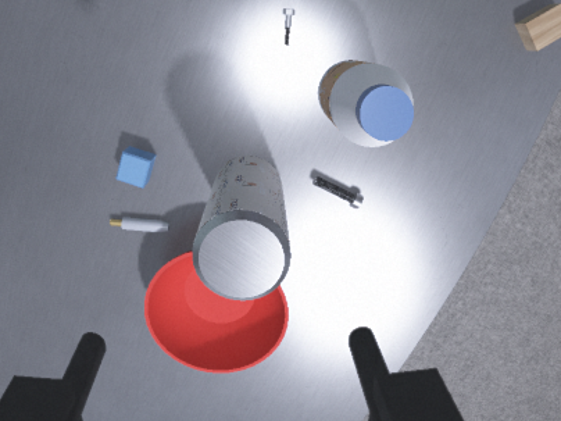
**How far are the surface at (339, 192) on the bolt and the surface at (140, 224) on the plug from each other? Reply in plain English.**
Straight-line distance, the surface at (339, 192) on the bolt to the surface at (140, 224) on the plug: 15.8 cm.

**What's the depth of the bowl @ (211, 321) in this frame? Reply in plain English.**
Measured from the camera, the bowl @ (211, 321) is 41.6 cm away.

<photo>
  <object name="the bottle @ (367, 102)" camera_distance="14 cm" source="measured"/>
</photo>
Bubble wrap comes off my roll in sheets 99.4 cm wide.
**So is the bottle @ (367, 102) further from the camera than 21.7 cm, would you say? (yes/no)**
No.

